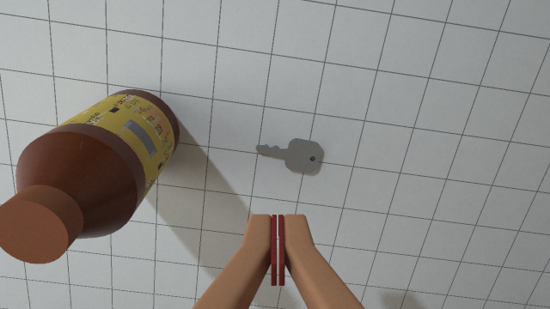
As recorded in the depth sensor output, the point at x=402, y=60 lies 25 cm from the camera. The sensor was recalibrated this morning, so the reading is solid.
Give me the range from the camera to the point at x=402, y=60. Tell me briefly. Based on your figure, 25 cm.
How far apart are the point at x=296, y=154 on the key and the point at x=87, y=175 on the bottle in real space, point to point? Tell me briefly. It comes to 14 cm.
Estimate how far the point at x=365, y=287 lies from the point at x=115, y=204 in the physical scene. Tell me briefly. 23 cm
